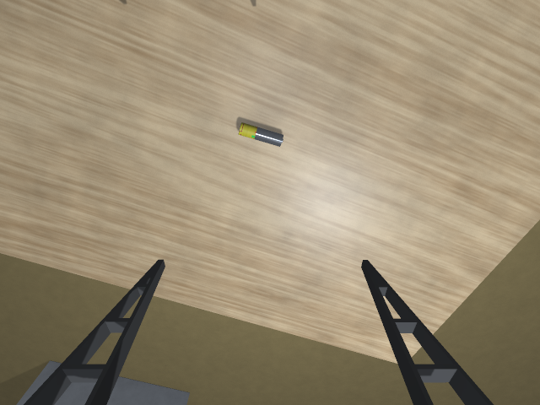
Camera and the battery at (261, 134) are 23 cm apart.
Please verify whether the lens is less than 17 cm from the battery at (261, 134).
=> no
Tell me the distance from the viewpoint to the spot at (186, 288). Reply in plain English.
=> The z-distance from the camera to the spot at (186, 288) is 32 cm.
